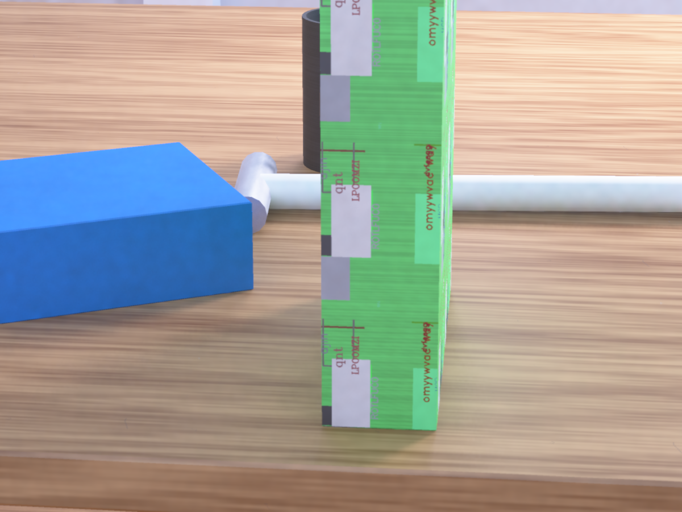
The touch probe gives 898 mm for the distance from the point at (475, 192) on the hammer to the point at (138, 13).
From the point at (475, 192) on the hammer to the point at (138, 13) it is 898 mm.
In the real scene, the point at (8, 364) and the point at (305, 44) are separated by 496 mm, point to point.
